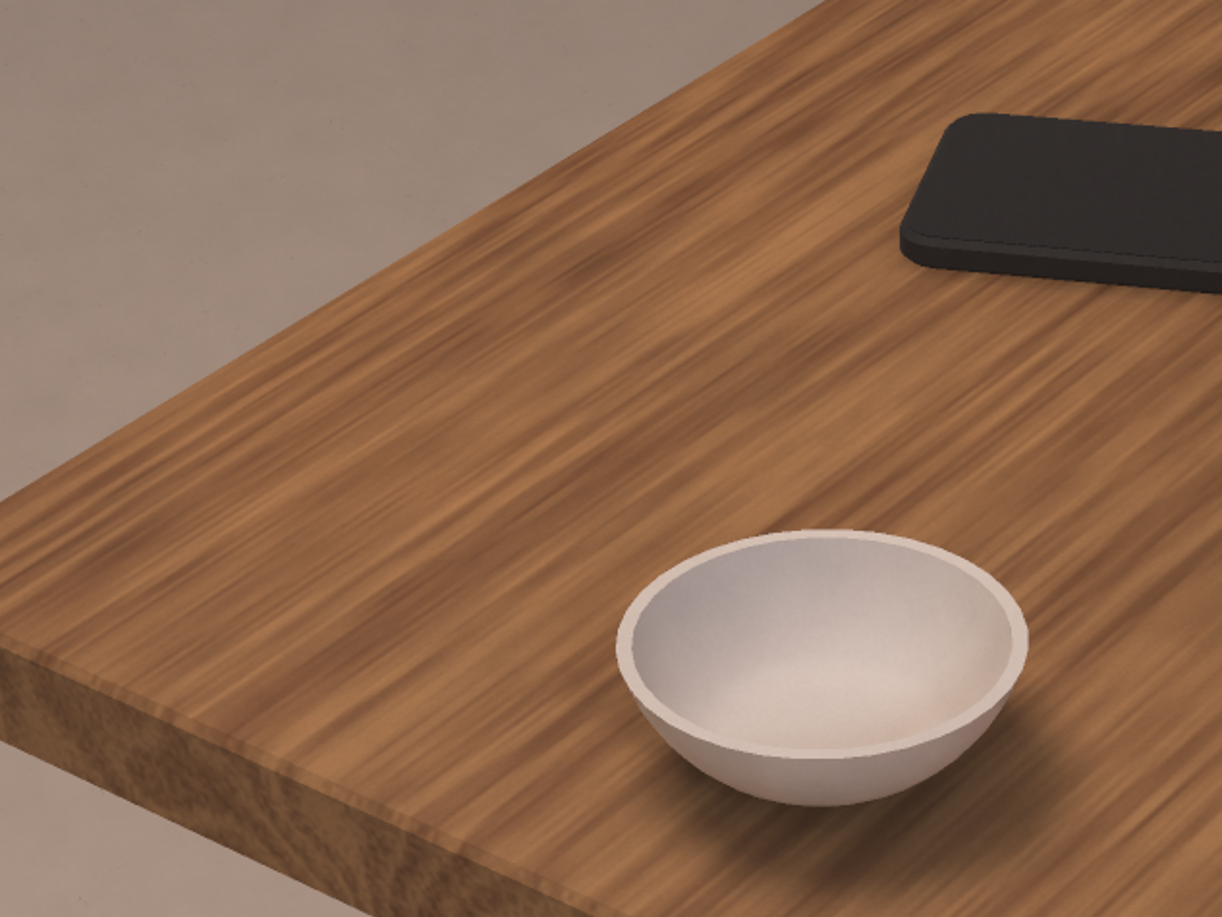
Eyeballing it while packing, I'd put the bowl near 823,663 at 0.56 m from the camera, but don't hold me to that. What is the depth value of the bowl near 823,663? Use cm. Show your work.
Real size ≈ 7.5 cm
Edges: (620, 667), (1022, 667)
Size in the image = 1022 - 620 = 402 px
Focal length ≈ 3760 px
Depth = focal length × real size / size in the image = 3760 × 7.5 / 402 = 70.1 cm
